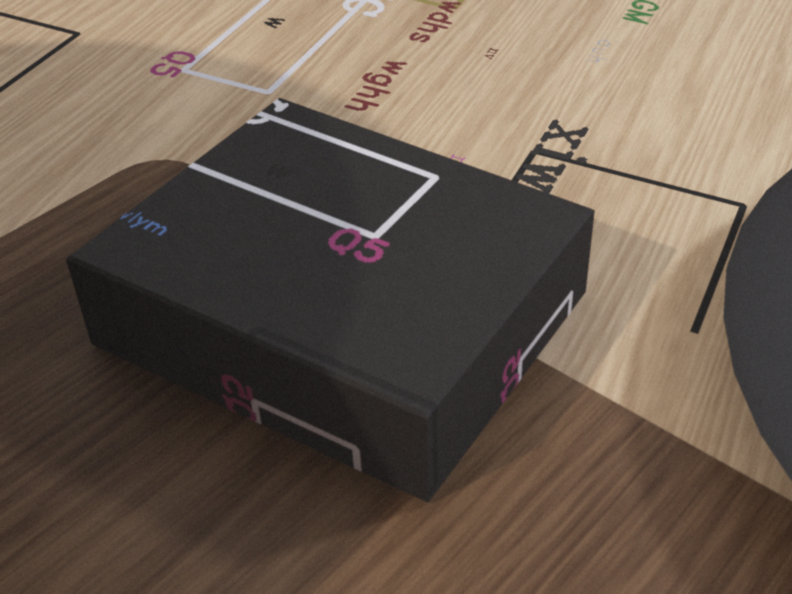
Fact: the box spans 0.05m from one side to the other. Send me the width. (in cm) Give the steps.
Actual size ≈ 5.0 cm (given)
There's nothing to calculate: the width is 5.0 cm.
